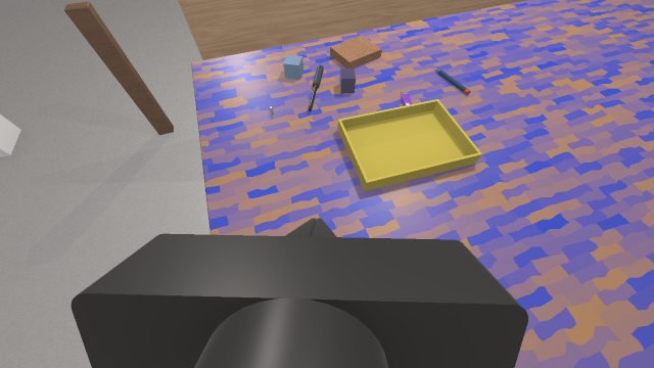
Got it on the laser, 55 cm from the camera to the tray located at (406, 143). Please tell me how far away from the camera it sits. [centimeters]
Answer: 55 centimetres
